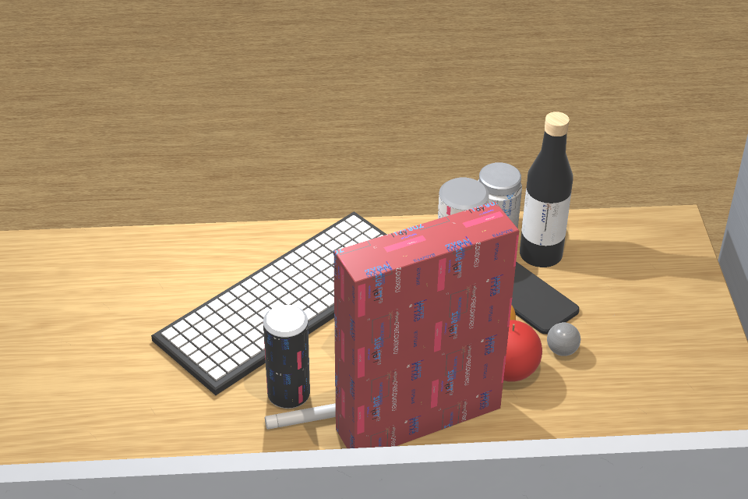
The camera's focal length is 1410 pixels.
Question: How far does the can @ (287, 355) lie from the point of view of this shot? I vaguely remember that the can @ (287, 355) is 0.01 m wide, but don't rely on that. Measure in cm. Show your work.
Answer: Real size: about 5.2 cm
Edges: (265, 357), (308, 356)
Apparent size = sqrt((308 - 265)^2 + (357 - 356)^2) = 43 px
Distance from the camera = focal length * real size / apparent size = 1410 * 5.2 / 43 = 170.5 cm
